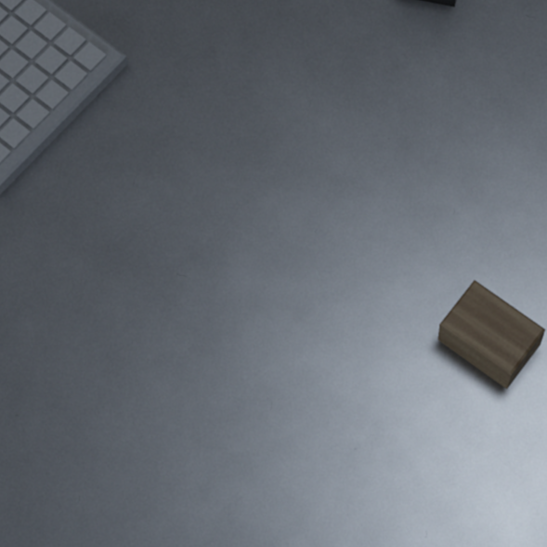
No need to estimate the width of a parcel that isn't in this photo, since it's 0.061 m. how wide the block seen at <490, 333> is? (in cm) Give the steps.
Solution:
Depth ~ 95.6 cm
Edges: (453, 307), (528, 360)
Span in pixels = sqrt((528 - 453)**2 + (360 - 307)**2) = 92 px
Focal length ~ 1520 px
Physical span = depth * span in pixels / focal length = 95.6 * 92 / 1520 = 5.8 cm
